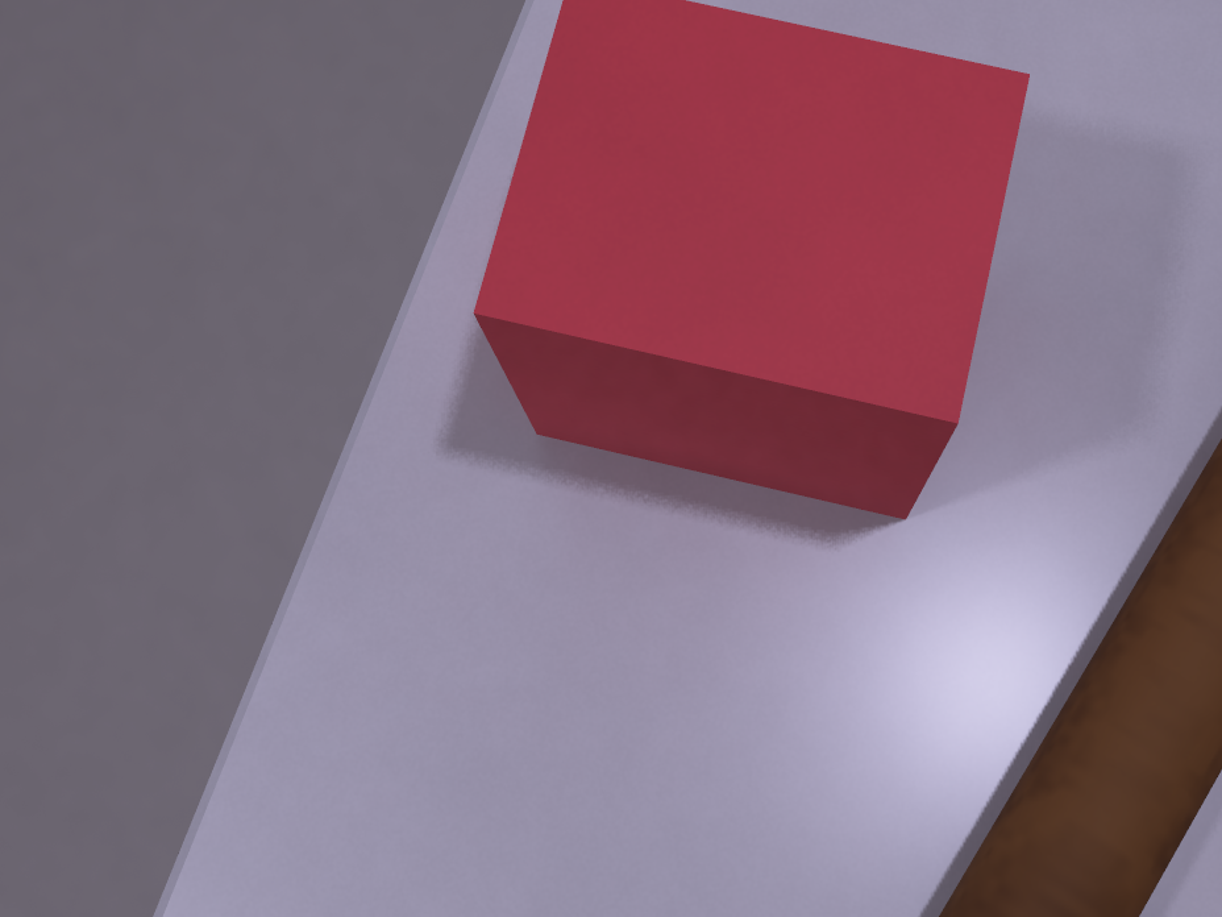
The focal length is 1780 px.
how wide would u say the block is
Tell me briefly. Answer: Something like 6.3 centimetres.
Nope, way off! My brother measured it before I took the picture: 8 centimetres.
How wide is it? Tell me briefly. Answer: 8 centimetres wide.
